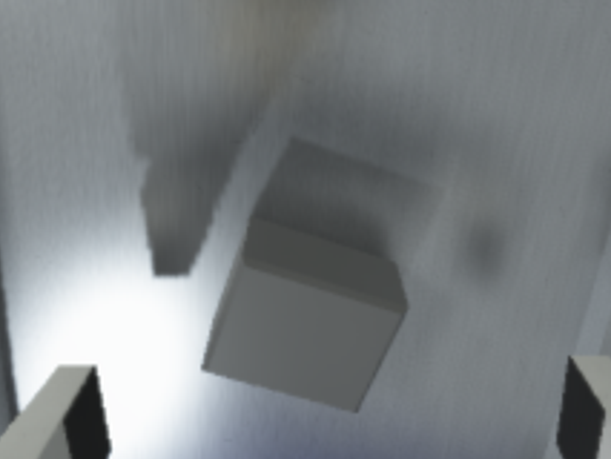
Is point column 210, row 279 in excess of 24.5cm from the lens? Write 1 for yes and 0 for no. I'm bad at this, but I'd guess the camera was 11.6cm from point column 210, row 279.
0.
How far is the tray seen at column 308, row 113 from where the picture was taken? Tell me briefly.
Close to 14cm.
